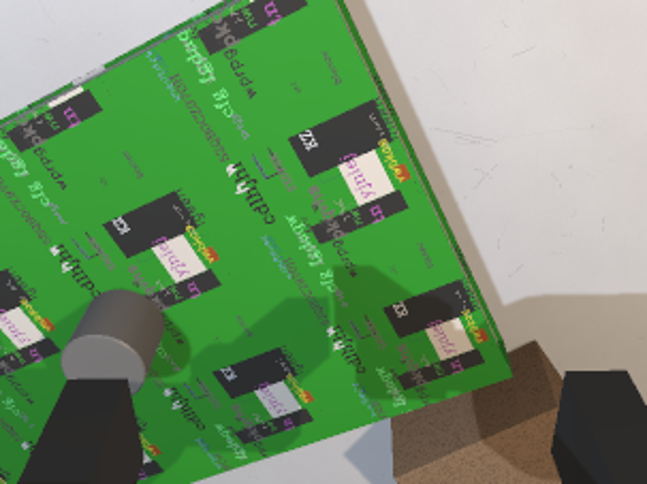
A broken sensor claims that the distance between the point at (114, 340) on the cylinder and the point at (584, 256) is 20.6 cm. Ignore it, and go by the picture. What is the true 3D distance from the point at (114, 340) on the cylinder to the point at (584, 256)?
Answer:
16.8 cm
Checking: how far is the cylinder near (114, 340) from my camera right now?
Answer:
23 cm
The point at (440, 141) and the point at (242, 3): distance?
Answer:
8.2 cm
